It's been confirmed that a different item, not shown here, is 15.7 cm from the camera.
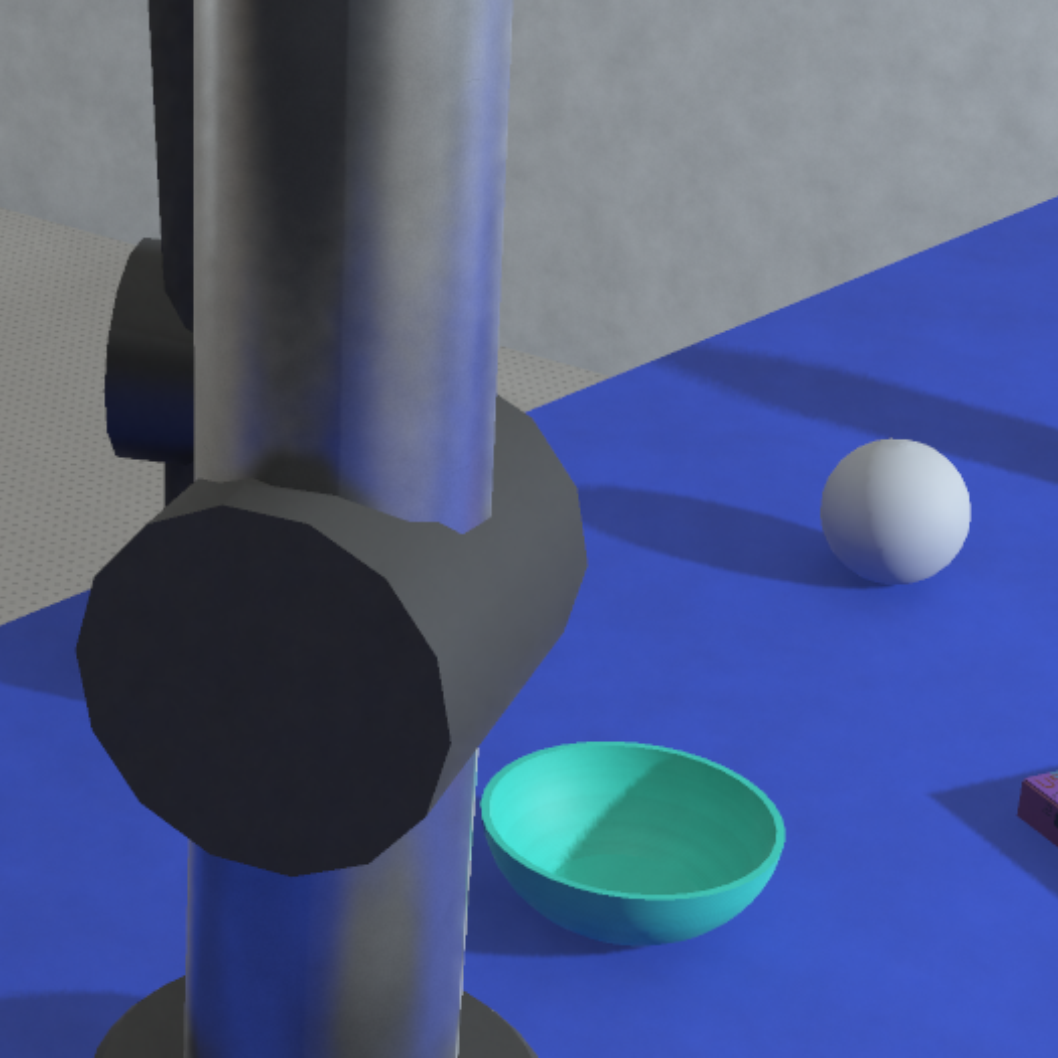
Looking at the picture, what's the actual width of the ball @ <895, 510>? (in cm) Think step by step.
Distance from the camera ≈ 120.4 cm
Opposite edges: (821, 511), (970, 511)
Apparent size = 970 − 821 = 149 px
Focal length ≈ 2760 px
Real size = distance from the camera × apparent size ÷ focal length = 120.4 × 149 ÷ 2760 = 6.5 cm
